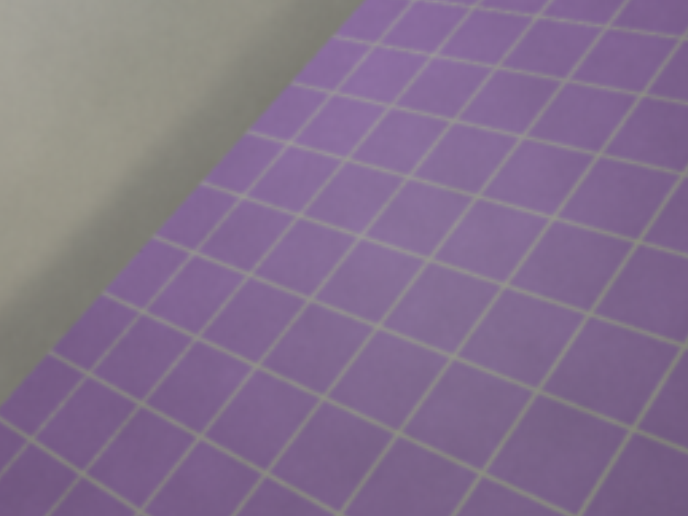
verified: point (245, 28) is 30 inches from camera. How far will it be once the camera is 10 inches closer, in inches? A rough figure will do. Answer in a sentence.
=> Going by the figure you gave, it's 20 inches.
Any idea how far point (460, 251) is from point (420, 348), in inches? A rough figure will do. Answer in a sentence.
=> The straight-line distance between point (460, 251) and point (420, 348) is 2 inches.
